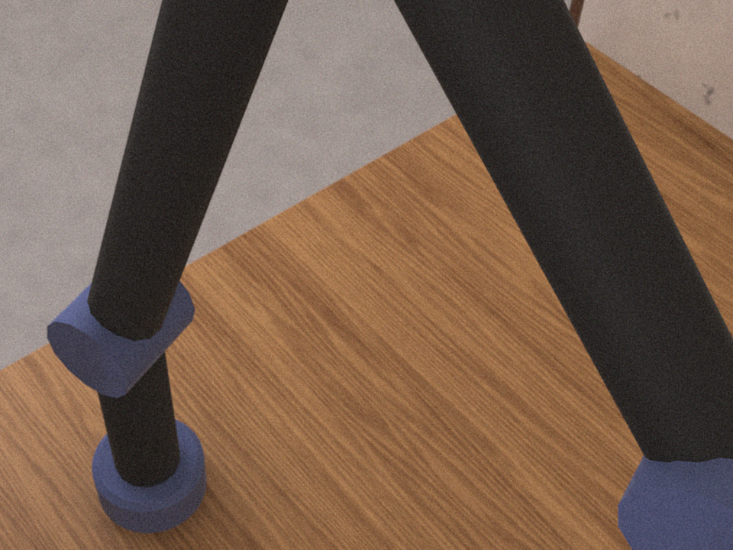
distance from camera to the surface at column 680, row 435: 34 centimetres
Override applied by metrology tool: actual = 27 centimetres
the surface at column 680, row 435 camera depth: 27 centimetres
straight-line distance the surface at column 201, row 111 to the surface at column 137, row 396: 20 centimetres
